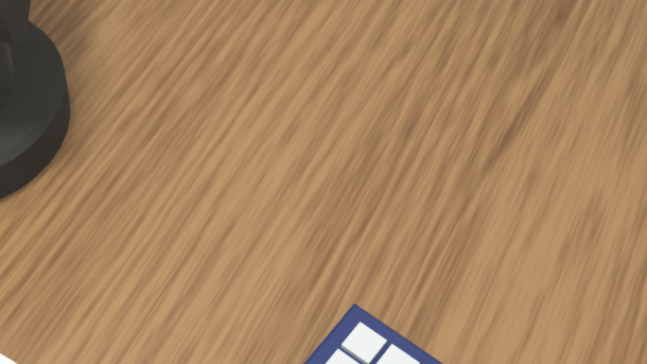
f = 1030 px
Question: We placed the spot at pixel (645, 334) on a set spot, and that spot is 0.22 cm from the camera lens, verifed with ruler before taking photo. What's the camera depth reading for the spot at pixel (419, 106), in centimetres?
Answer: Roughly 62.8 cm

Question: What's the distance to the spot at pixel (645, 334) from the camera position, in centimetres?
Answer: 0.22 cm can't be right. It looks like about 54.8 cm.

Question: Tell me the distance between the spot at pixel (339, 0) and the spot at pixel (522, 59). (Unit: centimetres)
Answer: Roughly 12.3 cm

